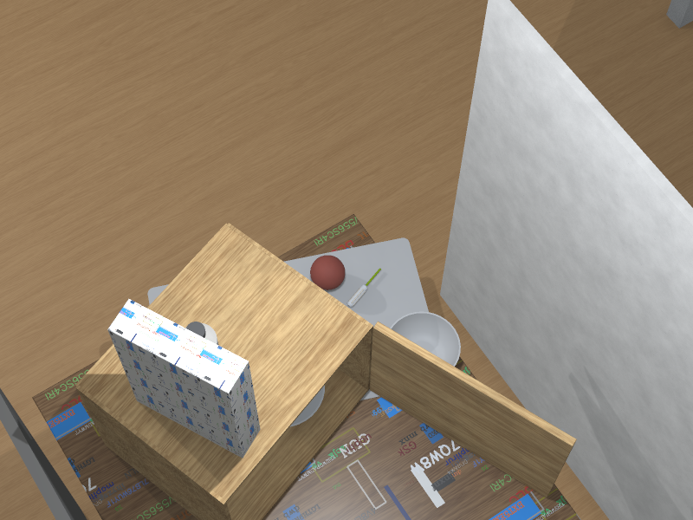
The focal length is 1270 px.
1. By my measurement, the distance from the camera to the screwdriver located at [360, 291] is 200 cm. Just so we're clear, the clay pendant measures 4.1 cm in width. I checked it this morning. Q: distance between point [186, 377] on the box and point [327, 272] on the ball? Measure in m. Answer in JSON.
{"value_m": 0.54}
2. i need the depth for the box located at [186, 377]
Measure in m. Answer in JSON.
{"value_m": 1.46}
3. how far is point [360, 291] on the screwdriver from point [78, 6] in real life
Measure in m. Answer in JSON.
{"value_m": 1.36}
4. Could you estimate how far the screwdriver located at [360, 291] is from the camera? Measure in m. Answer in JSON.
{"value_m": 2}
